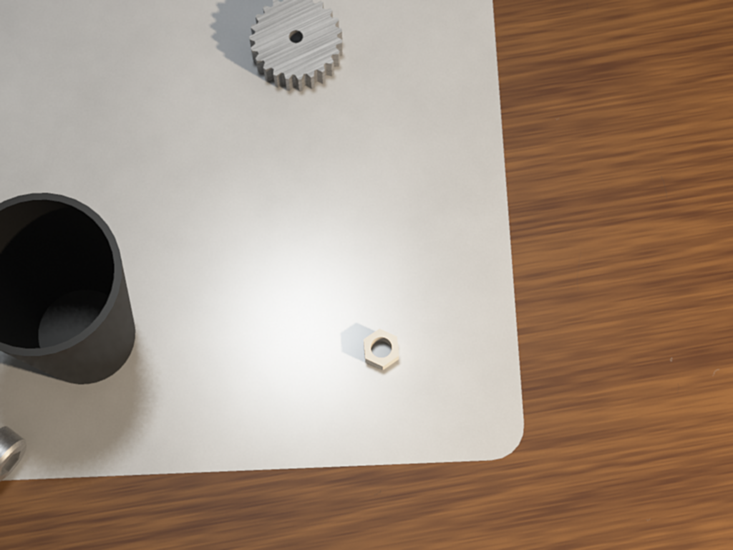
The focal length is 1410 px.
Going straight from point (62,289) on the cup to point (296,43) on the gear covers 0.17 m.
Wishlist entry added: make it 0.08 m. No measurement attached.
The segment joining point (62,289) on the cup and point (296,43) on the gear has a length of 0.17 m.
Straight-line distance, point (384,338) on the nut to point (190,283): 0.1 m.
